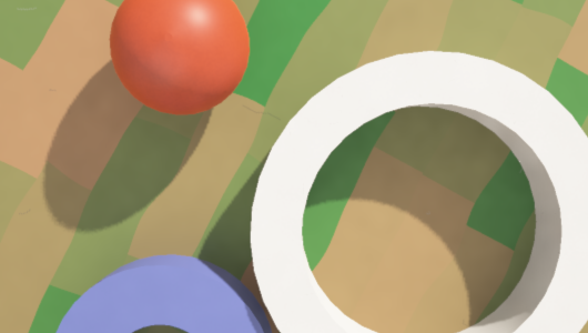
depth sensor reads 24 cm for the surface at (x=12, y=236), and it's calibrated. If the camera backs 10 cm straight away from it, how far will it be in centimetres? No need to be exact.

34 cm.

